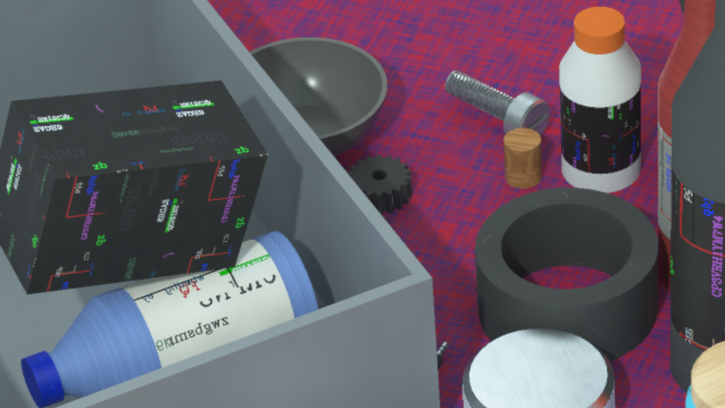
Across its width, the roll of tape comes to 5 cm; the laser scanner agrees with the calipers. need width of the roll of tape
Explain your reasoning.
True size = 5.0 cm (as stated)
There's nothing to calculate: the width is 5.0 cm.
